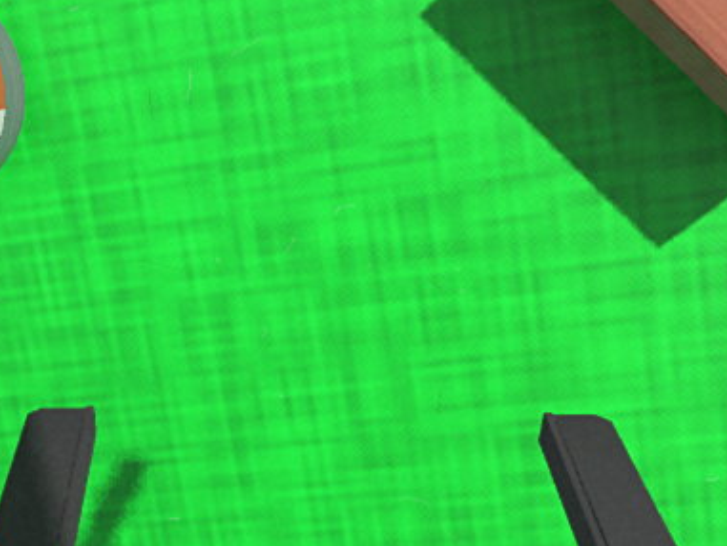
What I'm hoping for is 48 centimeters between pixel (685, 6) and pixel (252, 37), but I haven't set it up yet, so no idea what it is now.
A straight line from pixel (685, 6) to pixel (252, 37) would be 12 centimeters long.
